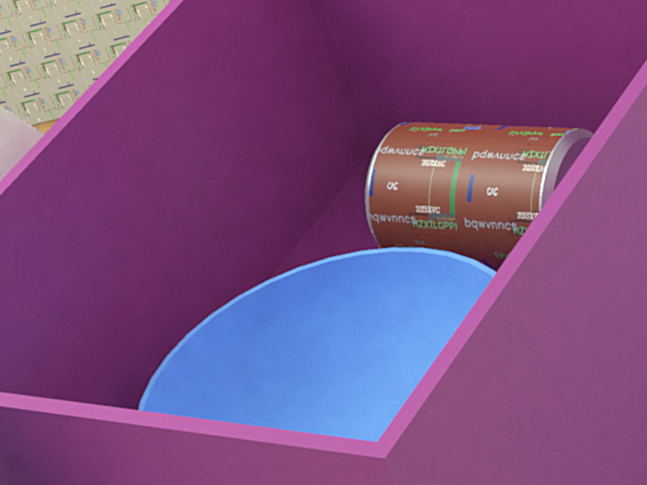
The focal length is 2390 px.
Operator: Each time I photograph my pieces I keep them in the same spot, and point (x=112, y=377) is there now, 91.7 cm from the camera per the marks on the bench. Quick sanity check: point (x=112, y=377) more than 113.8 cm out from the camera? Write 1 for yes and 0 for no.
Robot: 0
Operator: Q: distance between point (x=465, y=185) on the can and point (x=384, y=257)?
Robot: About 4.4 cm.
